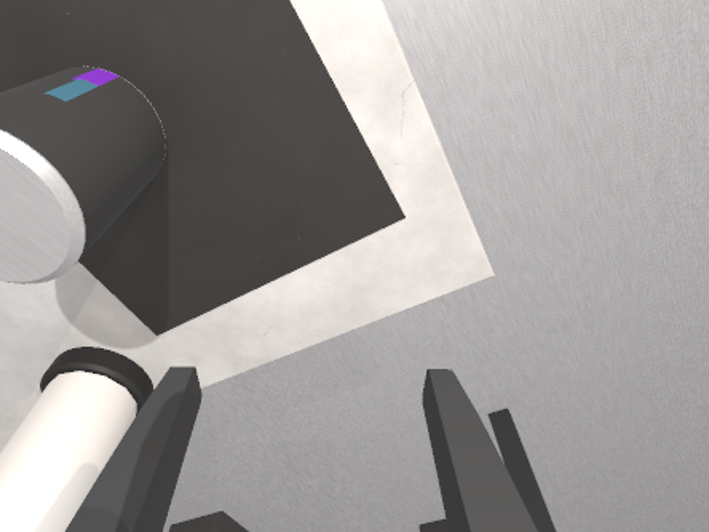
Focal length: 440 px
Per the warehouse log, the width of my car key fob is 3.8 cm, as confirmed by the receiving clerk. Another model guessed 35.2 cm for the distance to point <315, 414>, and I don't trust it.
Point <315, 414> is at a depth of 176.7 cm.
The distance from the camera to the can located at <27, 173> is 15.4 cm.
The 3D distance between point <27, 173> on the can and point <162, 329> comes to 21.1 cm.
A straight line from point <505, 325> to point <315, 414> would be 82 cm long.
